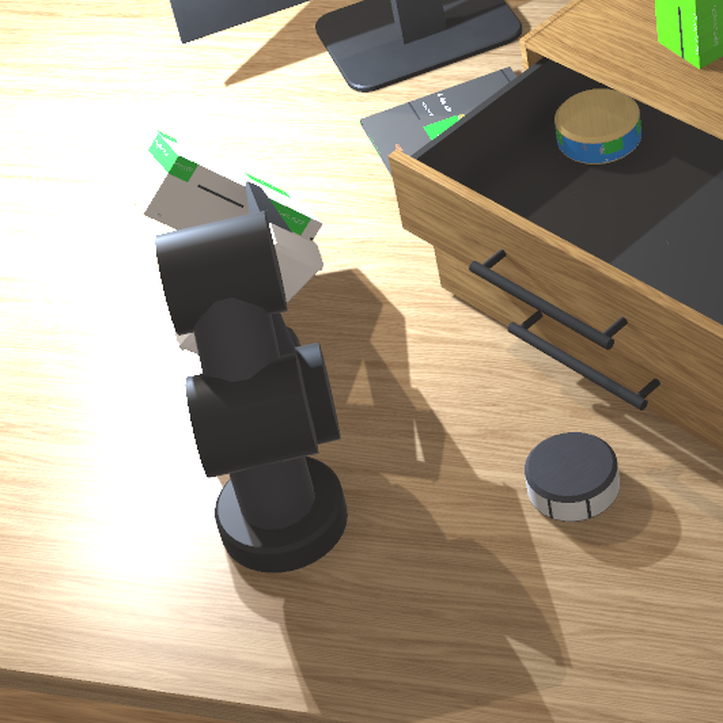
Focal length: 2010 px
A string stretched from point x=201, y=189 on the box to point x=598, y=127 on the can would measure 1.3 feet.
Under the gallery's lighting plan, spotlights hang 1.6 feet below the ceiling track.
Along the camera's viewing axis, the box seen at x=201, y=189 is 6.5 feet out.
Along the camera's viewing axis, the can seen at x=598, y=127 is 6.5 feet out.
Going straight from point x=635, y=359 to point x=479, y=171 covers 1 foot.
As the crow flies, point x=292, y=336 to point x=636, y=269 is 1.1 feet.
